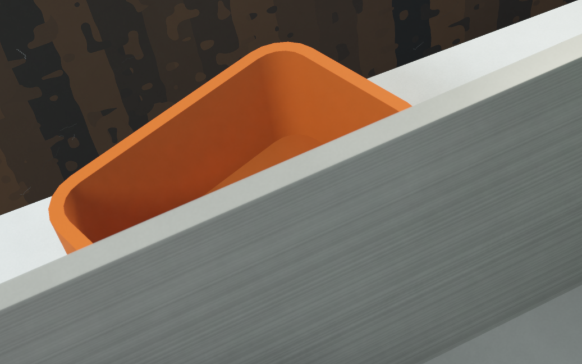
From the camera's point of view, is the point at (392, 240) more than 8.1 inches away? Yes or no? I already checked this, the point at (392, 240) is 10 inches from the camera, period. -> yes
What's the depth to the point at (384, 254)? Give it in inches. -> approximately 10.1 inches
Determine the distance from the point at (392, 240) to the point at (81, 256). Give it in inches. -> approximately 3.5 inches
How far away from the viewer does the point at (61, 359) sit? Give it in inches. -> approximately 8.9 inches
